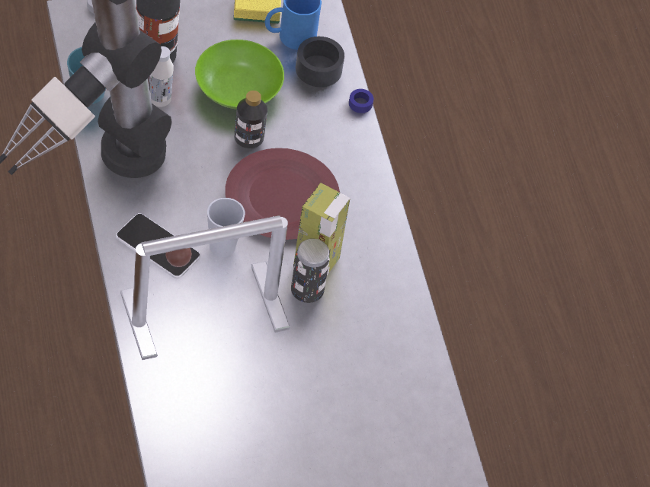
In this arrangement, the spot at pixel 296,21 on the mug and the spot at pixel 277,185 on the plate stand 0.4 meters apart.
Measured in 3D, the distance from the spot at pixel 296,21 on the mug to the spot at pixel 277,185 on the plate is 0.4 meters.
